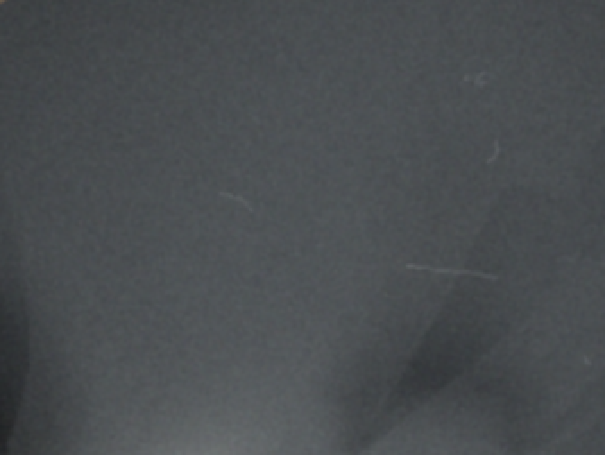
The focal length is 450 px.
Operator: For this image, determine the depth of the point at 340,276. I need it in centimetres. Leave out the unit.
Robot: 15.4
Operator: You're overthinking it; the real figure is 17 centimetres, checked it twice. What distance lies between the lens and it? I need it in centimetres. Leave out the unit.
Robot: 17
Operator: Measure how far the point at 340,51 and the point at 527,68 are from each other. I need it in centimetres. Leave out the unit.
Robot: 6.8
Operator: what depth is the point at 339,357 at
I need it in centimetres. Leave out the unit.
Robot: 17.4
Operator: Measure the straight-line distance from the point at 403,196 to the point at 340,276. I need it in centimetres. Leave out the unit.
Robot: 3.9
